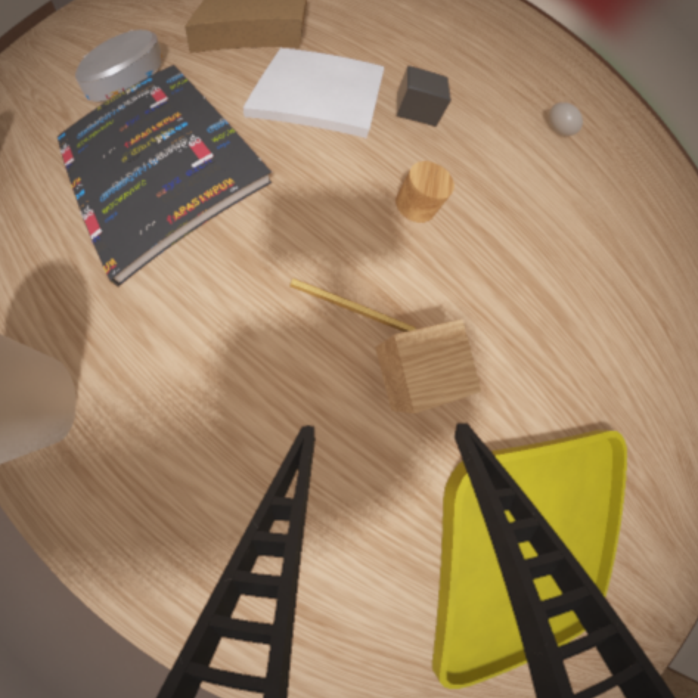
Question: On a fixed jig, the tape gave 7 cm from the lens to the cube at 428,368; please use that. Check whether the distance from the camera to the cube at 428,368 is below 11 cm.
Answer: Yes

